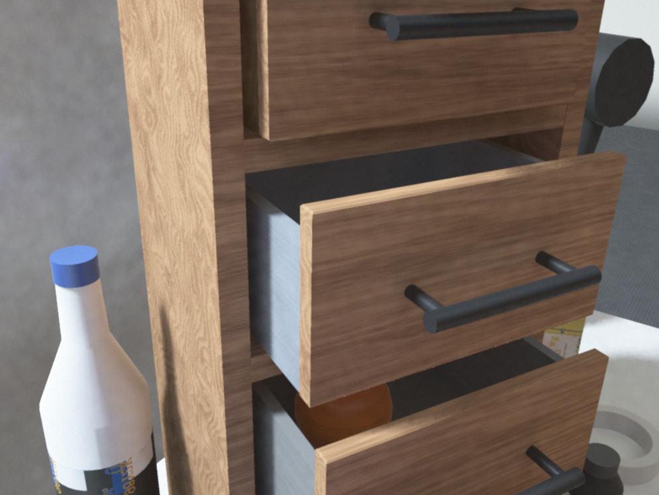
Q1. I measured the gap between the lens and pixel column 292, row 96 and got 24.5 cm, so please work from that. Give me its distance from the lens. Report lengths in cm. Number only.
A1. 24.5

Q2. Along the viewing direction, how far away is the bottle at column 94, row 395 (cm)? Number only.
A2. 35

